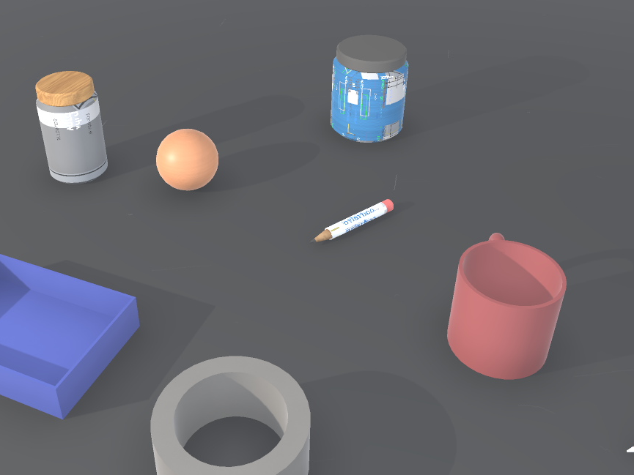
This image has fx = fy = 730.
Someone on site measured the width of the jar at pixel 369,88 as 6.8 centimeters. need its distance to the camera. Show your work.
Physical size = 6.8 cm (given)
Opposite edges: (332, 87), (406, 90)
Size in pixels = sqrt((406 - 332)^2 + (90 - 87)^2) = 74 px
Distance = focal length * physical size / size in pixels = 730 * 6.8 / 74 = 67.1 cm
